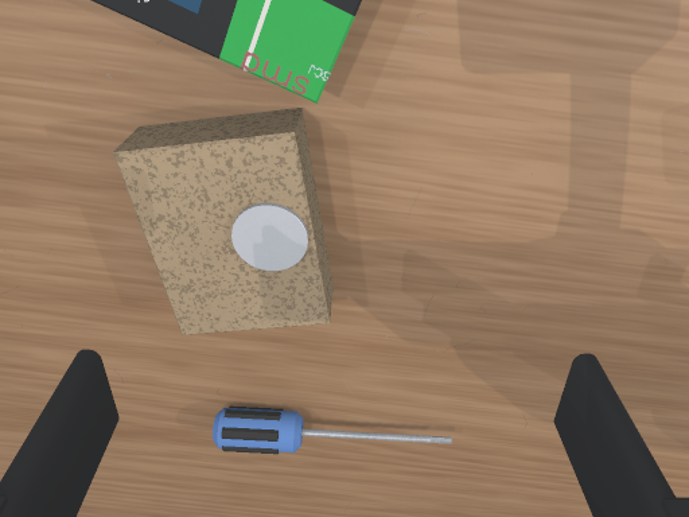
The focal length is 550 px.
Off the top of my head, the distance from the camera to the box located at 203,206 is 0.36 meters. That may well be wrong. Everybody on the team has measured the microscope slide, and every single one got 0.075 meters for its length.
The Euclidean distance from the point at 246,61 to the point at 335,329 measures 0.121 meters.
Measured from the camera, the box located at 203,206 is 0.175 meters away.
